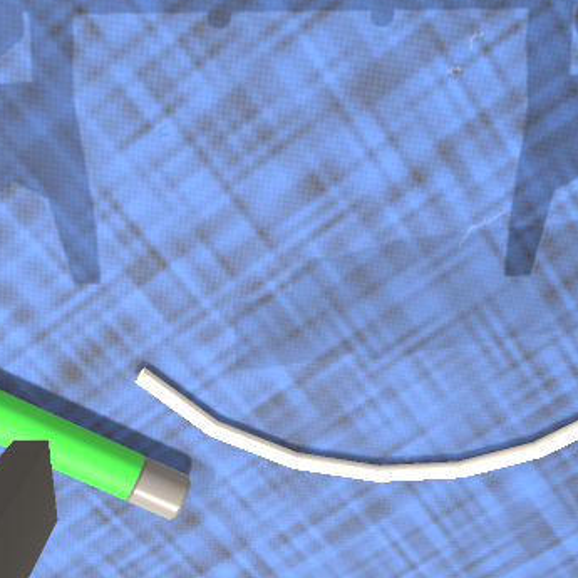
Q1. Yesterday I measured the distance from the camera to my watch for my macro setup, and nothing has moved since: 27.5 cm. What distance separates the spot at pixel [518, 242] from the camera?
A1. Maybe 16.6 cm.

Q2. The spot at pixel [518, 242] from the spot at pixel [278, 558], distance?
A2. approx 11.9 cm

